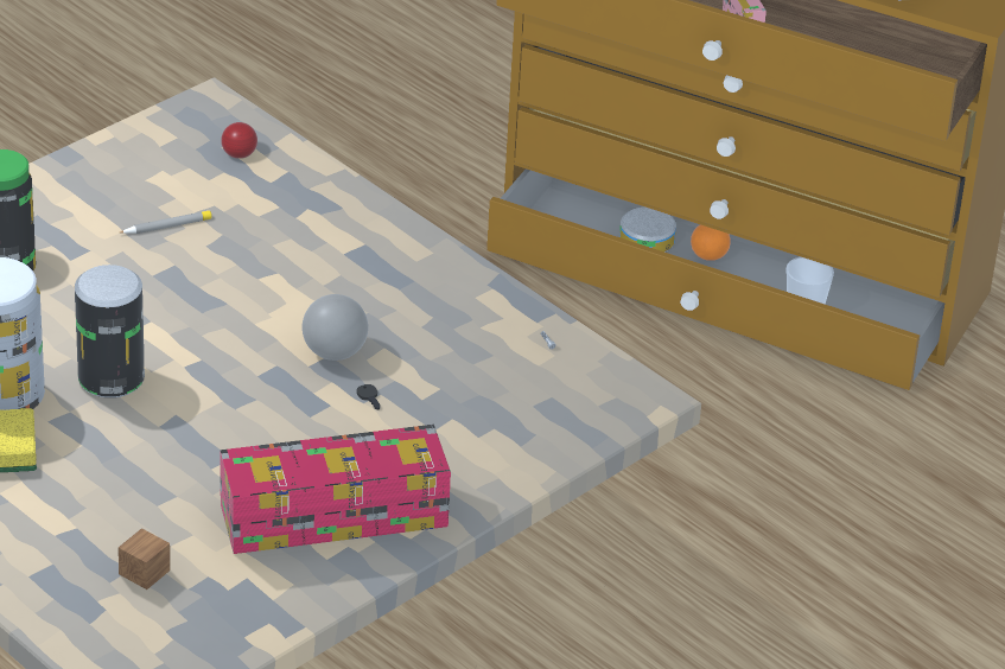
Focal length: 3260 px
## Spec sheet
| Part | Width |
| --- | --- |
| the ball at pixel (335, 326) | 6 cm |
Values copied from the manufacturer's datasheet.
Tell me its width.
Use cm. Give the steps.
Real size = 6.0 cm (as stated)
Answer: 6.0 cm
